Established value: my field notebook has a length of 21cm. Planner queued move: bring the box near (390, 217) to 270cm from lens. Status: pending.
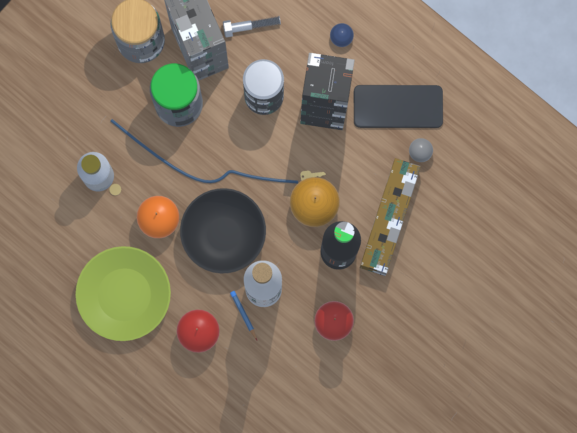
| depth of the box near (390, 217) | 252cm. |
